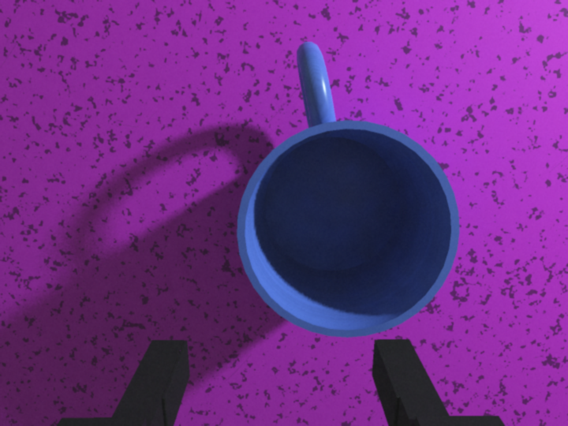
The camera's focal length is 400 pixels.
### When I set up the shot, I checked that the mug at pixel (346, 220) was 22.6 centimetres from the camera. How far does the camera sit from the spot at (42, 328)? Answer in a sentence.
It's 25 centimetres away.

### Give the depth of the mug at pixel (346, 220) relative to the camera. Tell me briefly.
22.6 centimetres from the camera.

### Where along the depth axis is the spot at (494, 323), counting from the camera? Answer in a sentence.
The camera is 23.5 centimetres from the spot at (494, 323).

